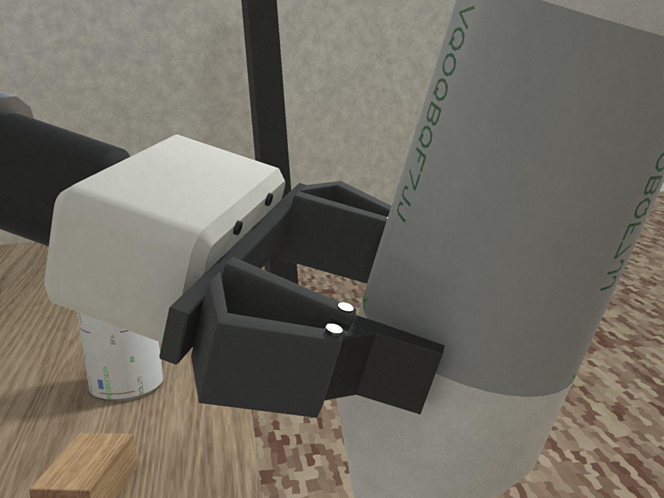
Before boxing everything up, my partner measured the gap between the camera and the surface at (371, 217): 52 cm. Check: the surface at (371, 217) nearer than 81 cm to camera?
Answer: Yes.
